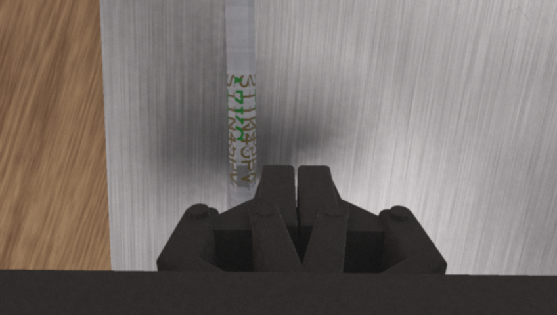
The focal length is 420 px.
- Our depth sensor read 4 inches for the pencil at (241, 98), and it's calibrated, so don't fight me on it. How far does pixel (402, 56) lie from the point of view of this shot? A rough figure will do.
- 4 inches
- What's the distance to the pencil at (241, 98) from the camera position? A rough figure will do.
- 4 inches
